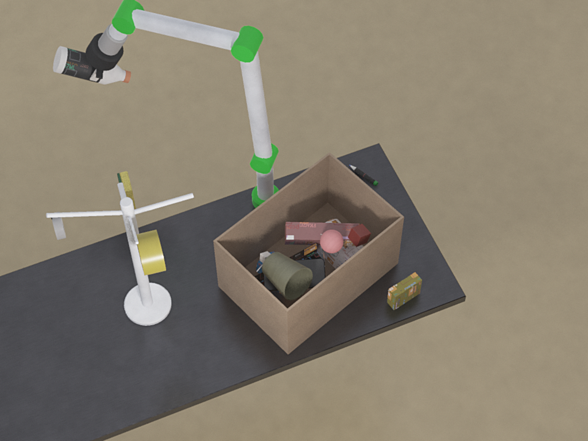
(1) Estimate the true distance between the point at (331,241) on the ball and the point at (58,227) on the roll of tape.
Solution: Roughly 0.67 m
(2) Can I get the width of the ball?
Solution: Roughly 0.06 m
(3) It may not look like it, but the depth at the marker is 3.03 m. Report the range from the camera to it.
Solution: 3.03 m
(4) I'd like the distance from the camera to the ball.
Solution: Roughly 2.73 m
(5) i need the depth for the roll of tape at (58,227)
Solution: Roughly 2.46 m
